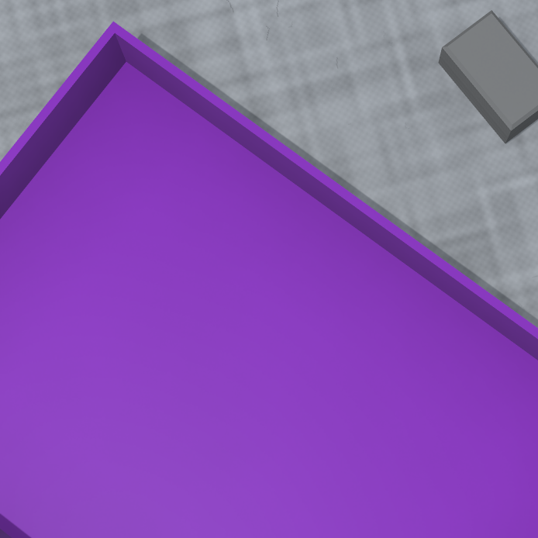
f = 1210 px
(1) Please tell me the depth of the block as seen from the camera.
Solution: 41.8 cm
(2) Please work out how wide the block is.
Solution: 2.5 cm
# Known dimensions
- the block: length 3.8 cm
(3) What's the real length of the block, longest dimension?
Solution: 3.8 cm
